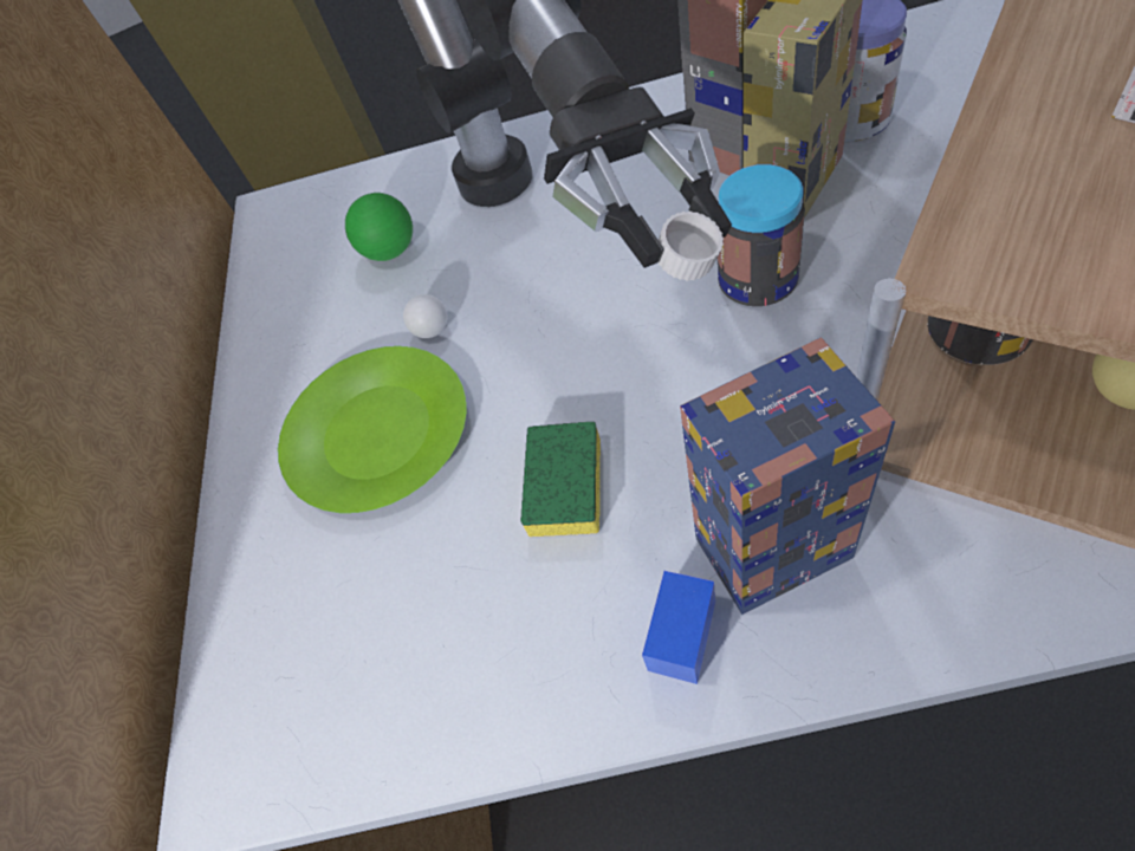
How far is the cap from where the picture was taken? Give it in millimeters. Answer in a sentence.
The cap sits 484 mm from the camera.
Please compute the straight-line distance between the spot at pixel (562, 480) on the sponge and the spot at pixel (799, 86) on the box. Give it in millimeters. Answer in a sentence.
Going straight from the spot at pixel (562, 480) on the sponge to the spot at pixel (799, 86) on the box covers 357 mm.
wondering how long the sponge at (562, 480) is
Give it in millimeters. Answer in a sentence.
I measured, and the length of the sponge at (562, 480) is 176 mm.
Along its longest axis, the sponge at (562, 480) measures 176 mm.
